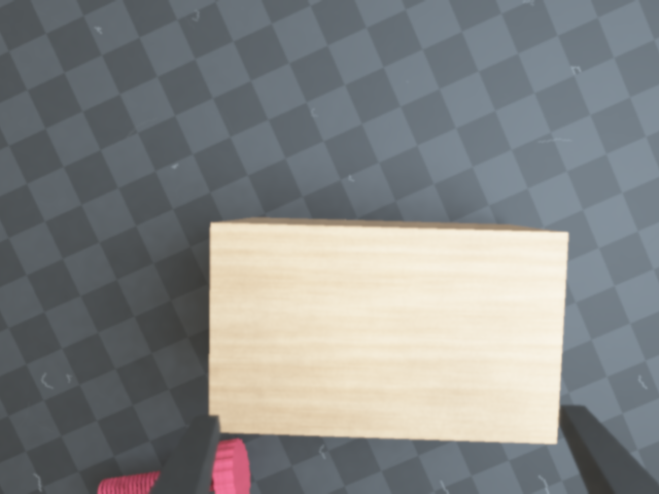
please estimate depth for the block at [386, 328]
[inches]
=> 6.1
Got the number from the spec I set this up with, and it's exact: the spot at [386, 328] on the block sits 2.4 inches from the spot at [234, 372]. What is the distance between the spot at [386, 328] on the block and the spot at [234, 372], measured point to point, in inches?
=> 2.4
